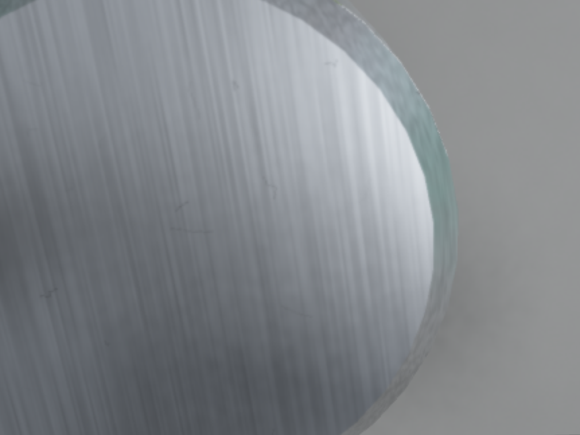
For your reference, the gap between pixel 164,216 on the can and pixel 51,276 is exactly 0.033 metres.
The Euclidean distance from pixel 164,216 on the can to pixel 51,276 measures 0.033 metres.
